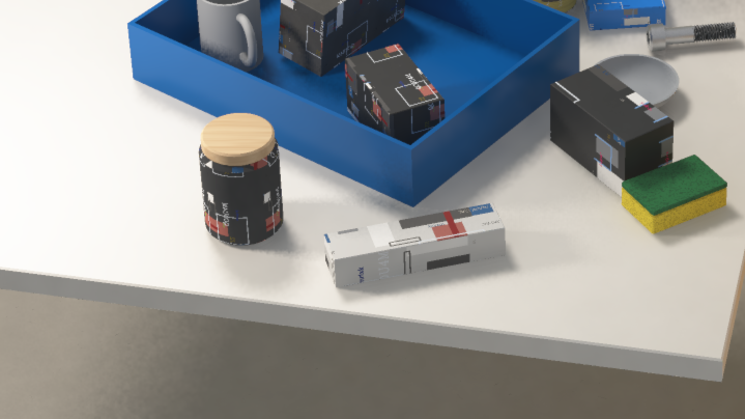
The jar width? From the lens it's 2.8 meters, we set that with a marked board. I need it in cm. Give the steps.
Depth = 280.0 cm (as stated)
Edge pixels: (201, 182), (280, 176)
Size in the image = √((280 − 201)² + (182 − 176)²) = 79 px
Focal length ≈ 2720 px
True size = depth × size in the image ÷ focal length = 280.0 × 79 ÷ 2720 = 8.1 cm
